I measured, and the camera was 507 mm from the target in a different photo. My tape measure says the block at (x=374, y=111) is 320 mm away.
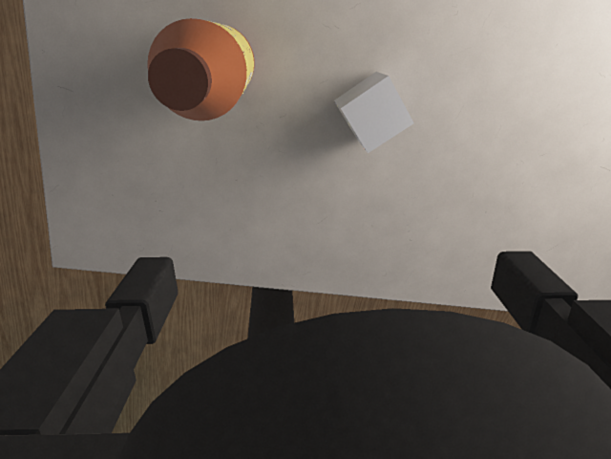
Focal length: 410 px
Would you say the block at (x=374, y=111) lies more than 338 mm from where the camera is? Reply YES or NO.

NO.

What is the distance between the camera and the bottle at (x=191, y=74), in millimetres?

189 mm.

